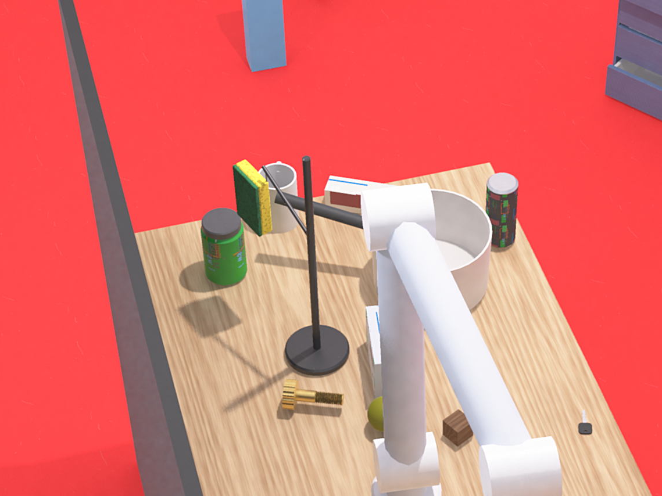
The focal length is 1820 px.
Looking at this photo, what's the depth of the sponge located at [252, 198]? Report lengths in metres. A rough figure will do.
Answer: The depth at the sponge located at [252, 198] is 2.9 m.
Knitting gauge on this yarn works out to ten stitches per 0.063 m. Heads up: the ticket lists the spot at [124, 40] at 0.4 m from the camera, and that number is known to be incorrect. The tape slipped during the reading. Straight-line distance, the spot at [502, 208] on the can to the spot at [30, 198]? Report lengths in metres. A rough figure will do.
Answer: In the real scene, the spot at [502, 208] on the can and the spot at [30, 198] are separated by 1.5 m, point to point.
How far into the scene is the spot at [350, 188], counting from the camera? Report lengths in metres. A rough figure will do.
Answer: The distance from the camera to the spot at [350, 188] is 3.2 m.
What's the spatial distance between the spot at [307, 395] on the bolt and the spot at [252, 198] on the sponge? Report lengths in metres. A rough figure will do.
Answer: Straight-line distance, the spot at [307, 395] on the bolt to the spot at [252, 198] on the sponge: 0.3 m.
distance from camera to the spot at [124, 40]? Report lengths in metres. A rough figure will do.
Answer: The depth at the spot at [124, 40] is 4.6 m.
